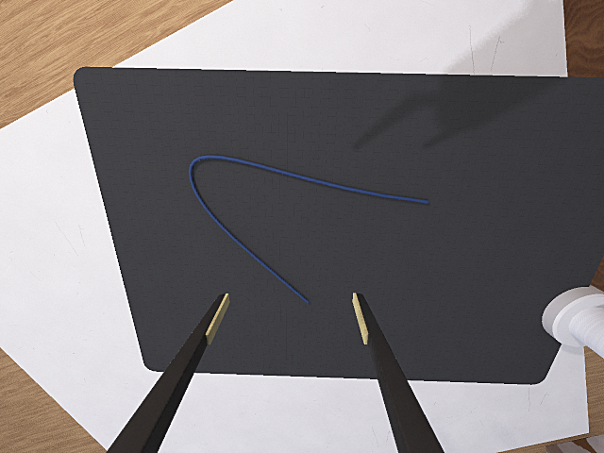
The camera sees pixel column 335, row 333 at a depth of 15 inches.
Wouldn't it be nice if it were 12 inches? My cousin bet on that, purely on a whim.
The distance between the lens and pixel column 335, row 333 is 15 inches.
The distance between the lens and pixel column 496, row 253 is 13 inches.
